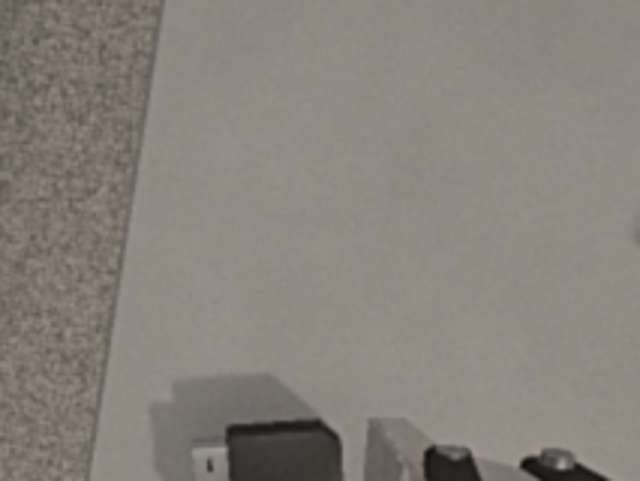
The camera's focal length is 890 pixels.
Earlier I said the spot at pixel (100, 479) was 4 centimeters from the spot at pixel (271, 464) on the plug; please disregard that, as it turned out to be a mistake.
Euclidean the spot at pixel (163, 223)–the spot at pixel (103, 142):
84 centimeters
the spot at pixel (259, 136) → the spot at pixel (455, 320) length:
9 centimeters
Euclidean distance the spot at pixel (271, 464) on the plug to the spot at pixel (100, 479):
6 centimeters
